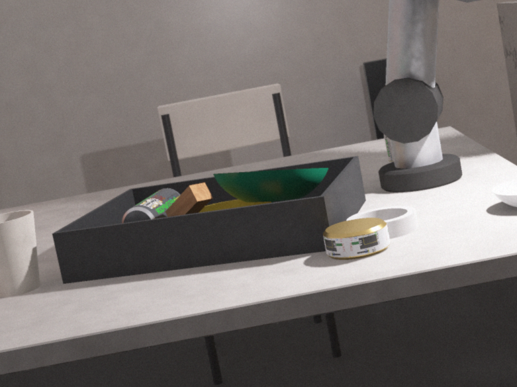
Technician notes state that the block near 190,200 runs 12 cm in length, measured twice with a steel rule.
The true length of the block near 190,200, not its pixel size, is 12 cm.
